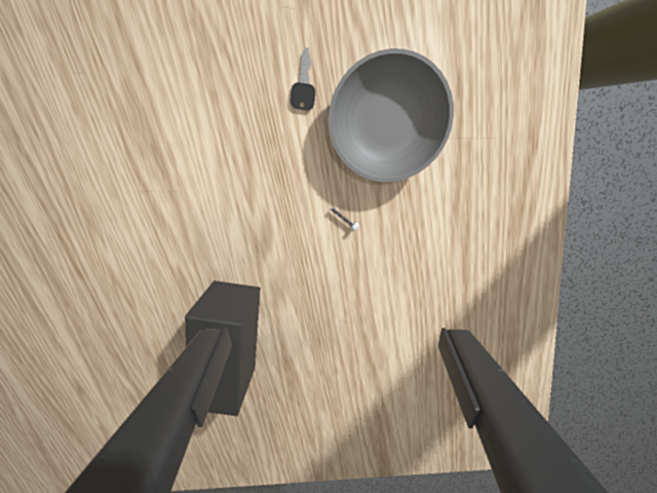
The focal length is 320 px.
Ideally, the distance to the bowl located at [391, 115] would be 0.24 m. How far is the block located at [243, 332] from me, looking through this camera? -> 0.283 m
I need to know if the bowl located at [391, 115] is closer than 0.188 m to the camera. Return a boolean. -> false
